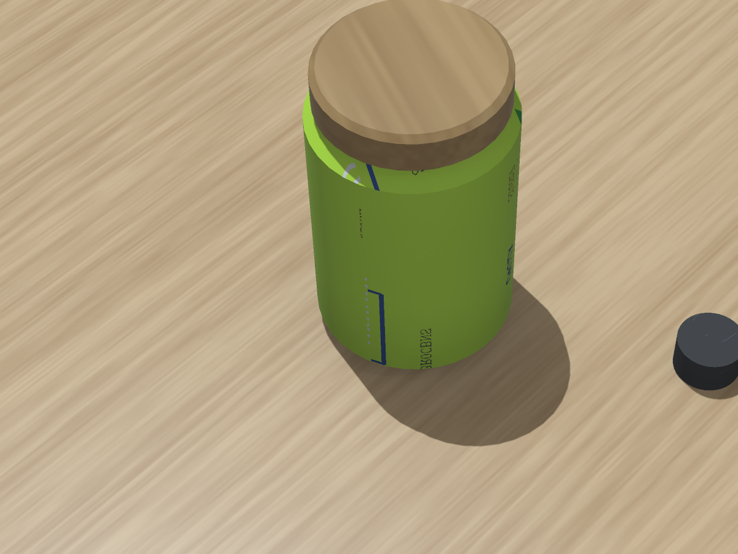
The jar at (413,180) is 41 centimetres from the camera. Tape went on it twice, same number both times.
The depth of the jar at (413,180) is 41 centimetres.
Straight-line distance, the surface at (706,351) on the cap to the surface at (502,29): 14.5 centimetres.
